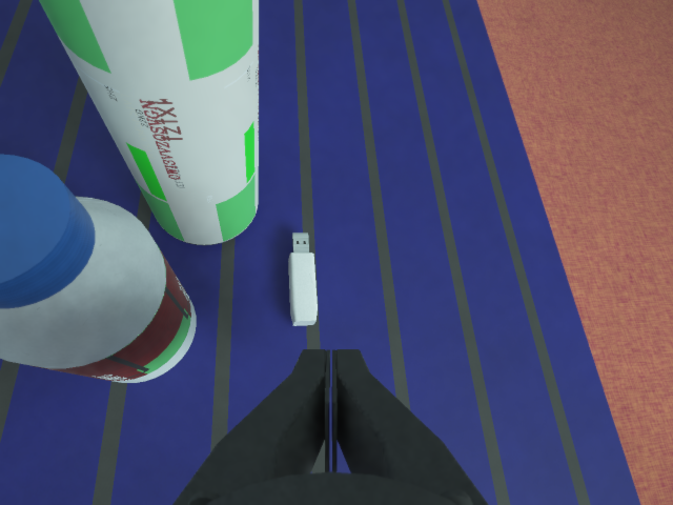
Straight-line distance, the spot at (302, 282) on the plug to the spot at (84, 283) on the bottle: 10.1 cm.
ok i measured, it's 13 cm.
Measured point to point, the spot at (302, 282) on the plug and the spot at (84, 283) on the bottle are 13 cm apart.
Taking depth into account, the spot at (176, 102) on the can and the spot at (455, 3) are 40.2 cm apart.
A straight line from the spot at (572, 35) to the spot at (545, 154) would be 100.3 cm long.
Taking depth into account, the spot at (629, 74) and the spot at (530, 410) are 265.6 cm apart.
